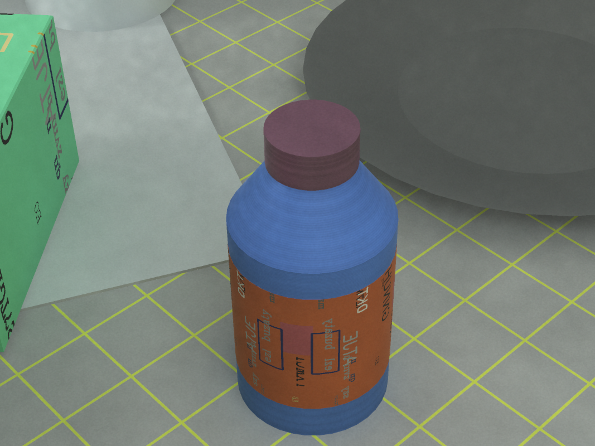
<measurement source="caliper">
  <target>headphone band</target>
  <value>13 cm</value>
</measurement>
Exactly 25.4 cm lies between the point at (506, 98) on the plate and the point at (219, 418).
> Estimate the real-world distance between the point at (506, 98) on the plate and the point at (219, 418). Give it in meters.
0.254
